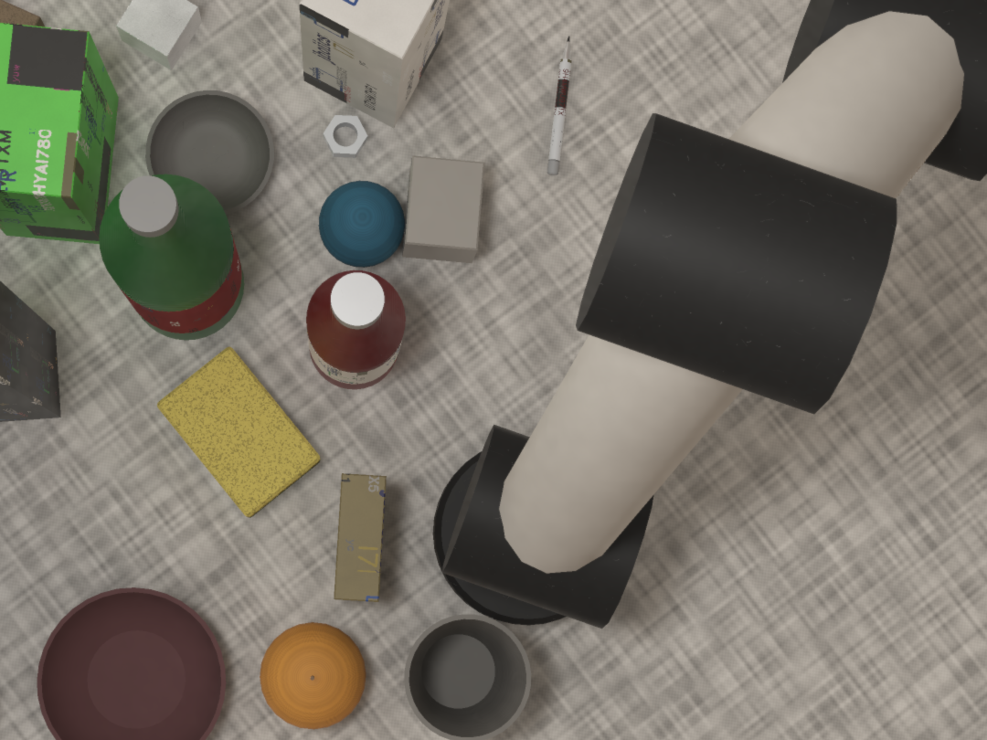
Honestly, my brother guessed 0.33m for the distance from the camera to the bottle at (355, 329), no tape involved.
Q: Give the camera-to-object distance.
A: 1.22m
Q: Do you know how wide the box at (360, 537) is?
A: 0.03m
